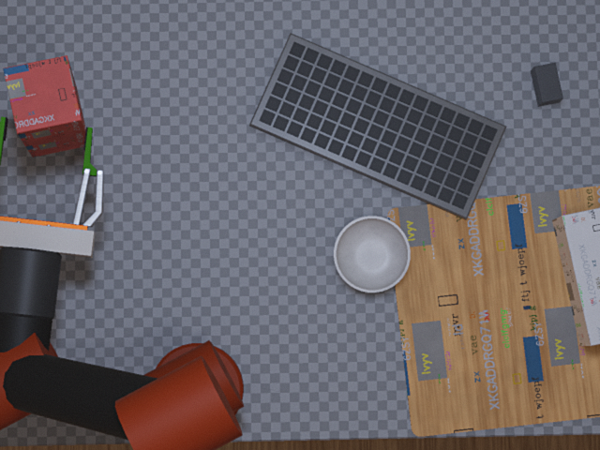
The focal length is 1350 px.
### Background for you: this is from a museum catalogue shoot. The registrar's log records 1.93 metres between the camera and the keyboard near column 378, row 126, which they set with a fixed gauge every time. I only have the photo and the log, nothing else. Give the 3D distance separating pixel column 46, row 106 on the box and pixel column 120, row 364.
About 0.44 metres

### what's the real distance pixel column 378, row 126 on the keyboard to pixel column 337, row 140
About 0.06 metres

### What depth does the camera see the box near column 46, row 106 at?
About 1.66 metres

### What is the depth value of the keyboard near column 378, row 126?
1.93 metres

